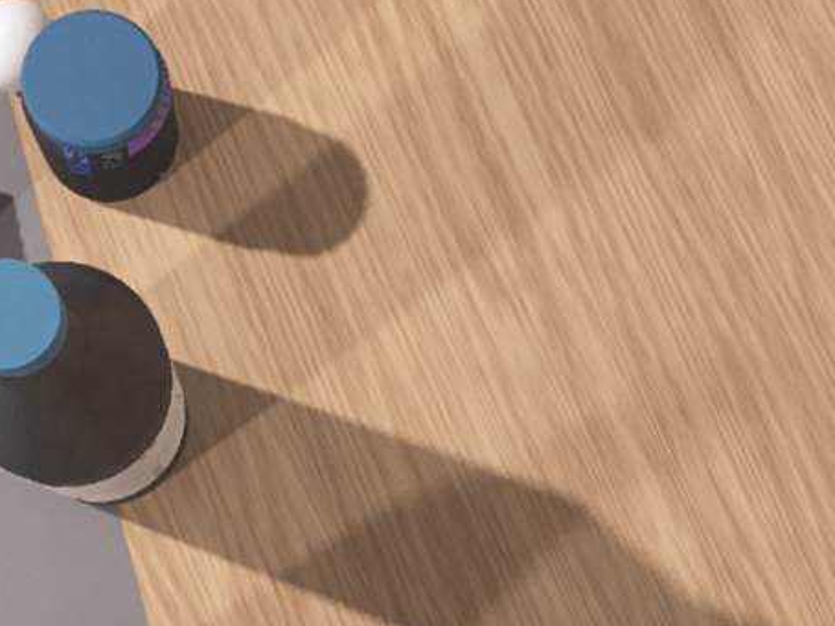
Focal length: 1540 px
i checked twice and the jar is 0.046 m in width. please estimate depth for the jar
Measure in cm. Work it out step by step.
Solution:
Physical size = 4.6 cm (as stated)
Edges: (35, 138), (168, 71)
Size in pixels = √((168 - 35)² + (138 - 71)²) = 149 px
Depth = focal length × physical size / size in pixels = 1540 × 4.6 / 149 = 47.5 cm
